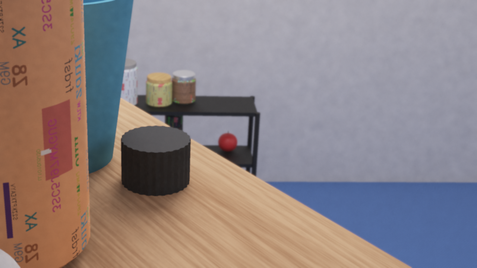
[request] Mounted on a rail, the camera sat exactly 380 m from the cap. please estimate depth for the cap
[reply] I think there's been a mix-up: it looks like 378 millimetres, not 380 m.
